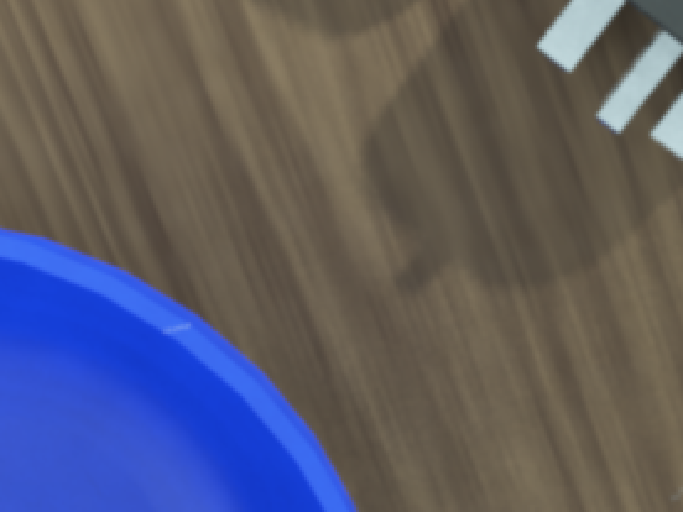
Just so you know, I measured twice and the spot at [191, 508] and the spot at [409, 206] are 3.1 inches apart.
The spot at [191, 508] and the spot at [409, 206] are 3.1 inches apart.
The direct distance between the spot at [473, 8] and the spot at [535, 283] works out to 2.3 inches.
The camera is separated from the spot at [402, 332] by 15.7 inches.
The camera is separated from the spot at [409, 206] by 15.4 inches.
